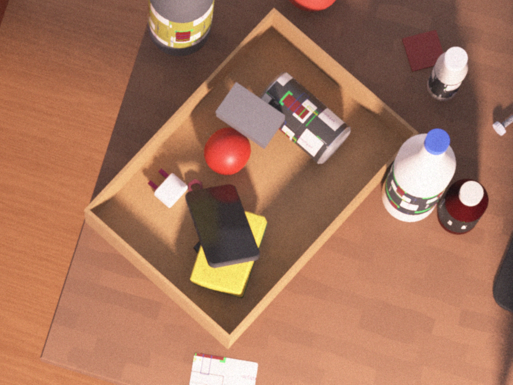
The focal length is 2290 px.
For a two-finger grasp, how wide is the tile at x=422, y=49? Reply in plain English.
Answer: For the tile at x=422, y=49, the width is 0.05 m.
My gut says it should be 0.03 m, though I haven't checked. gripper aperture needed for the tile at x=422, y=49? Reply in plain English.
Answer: Edge to edge, the tile at x=422, y=49 spans 0.05 m.
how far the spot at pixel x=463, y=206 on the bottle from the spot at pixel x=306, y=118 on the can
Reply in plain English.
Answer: A straight line from the spot at pixel x=463, y=206 on the bottle to the spot at pixel x=306, y=118 on the can would be 0.24 m long.
